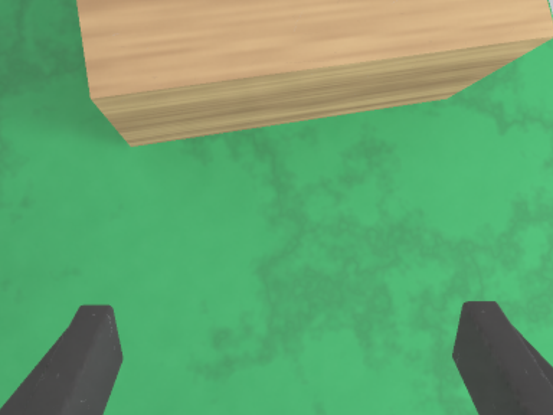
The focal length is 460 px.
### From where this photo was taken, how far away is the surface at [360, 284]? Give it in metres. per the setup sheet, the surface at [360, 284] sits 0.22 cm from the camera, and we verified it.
Roughly 0.219 m. The 0.22 cm figure must have the wrong number or unit.

